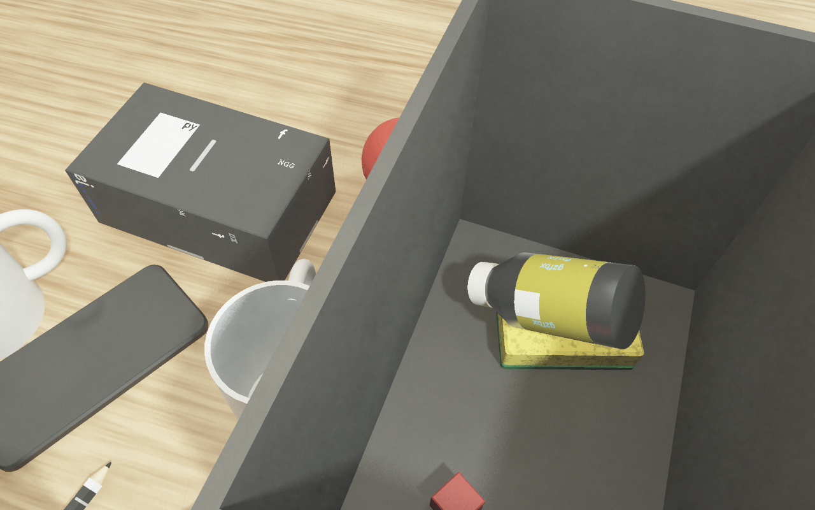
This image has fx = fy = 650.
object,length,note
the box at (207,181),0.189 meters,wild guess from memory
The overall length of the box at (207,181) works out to 0.175 meters.
